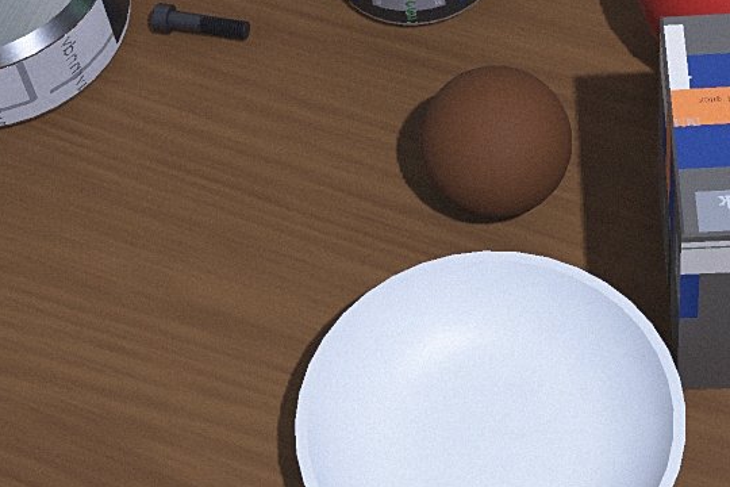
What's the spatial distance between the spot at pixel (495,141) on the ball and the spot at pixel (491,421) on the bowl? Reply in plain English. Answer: I'd say 0.074 metres.
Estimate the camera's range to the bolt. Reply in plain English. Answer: Roughly 0.594 metres from the viewpoint.
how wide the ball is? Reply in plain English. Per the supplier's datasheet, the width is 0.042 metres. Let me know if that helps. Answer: Using the given value, 0.042 metres.
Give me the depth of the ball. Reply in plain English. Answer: 0.519 metres from the camera.
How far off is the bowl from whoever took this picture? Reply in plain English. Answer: That's 0.507 metres.
